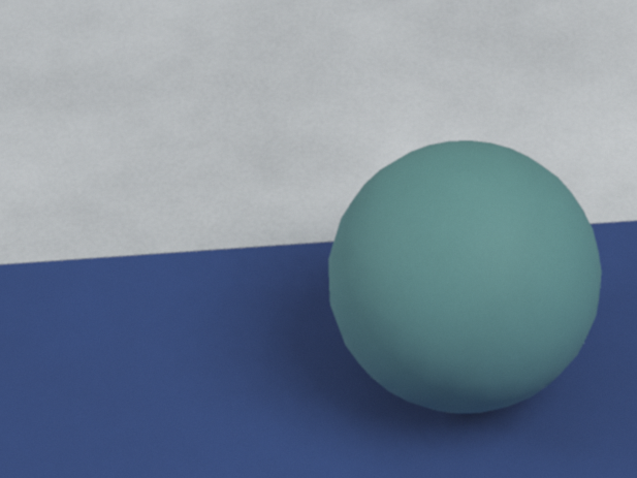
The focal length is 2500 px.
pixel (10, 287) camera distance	56.1cm.
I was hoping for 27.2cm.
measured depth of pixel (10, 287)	56.1cm.
